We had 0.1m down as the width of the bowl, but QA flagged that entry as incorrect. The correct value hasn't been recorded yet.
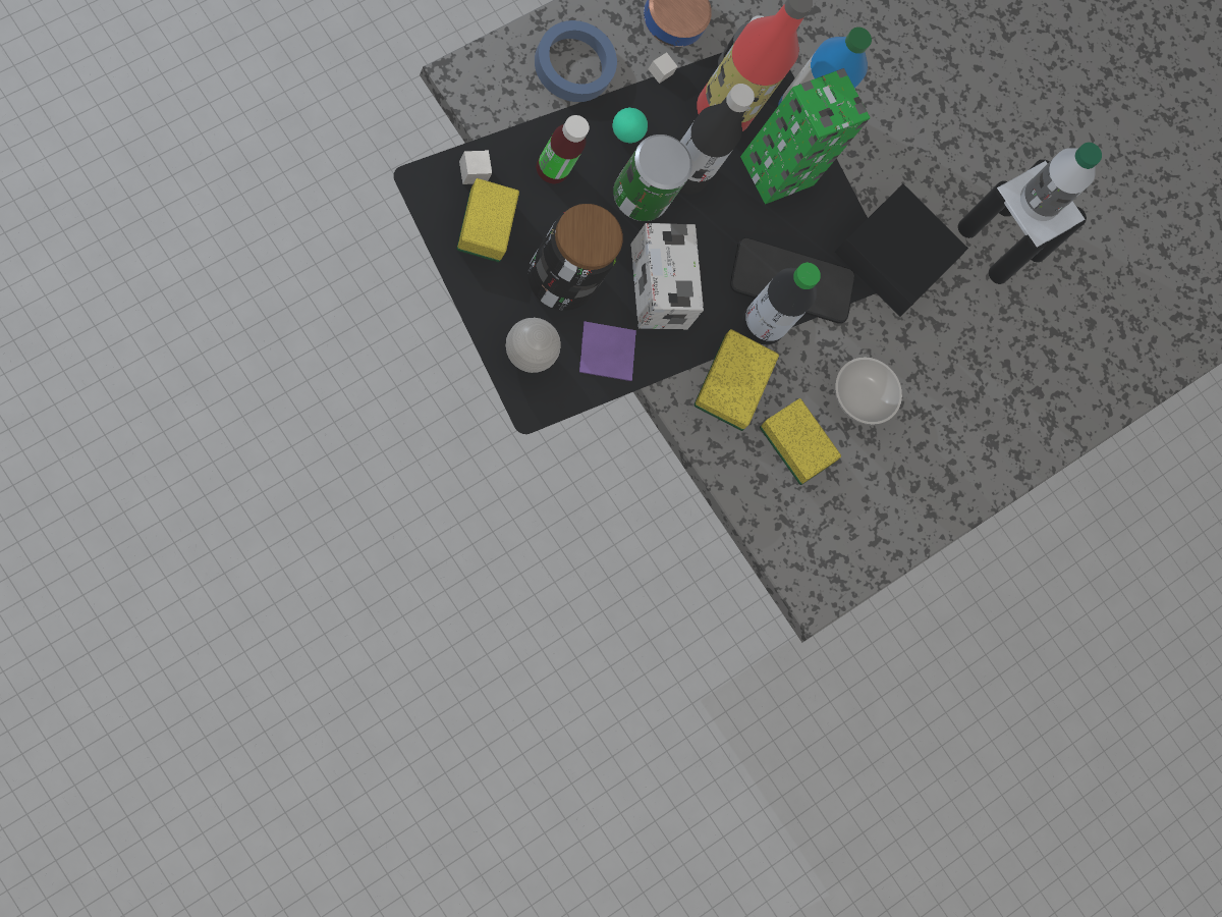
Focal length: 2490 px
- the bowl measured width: 0.09m
